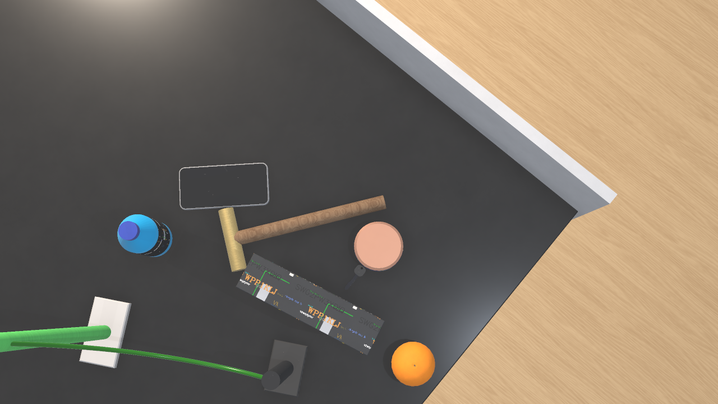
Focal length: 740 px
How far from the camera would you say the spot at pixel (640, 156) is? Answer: It's roughly 214.6 centimeters from the lens.
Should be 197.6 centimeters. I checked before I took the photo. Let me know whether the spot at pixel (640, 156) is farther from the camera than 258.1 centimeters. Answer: no
